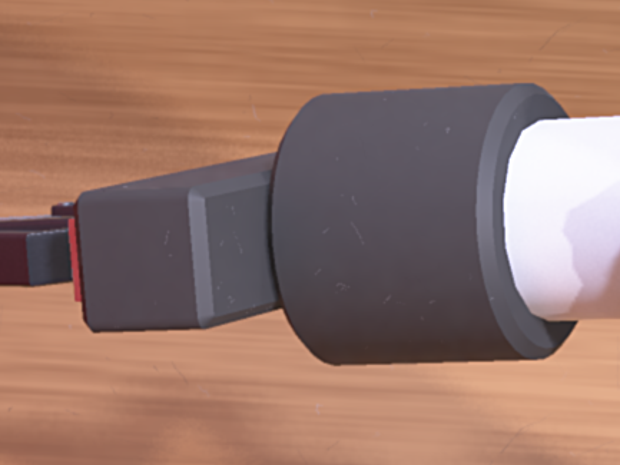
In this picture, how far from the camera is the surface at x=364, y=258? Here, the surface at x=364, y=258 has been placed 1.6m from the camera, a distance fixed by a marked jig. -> 1.6m
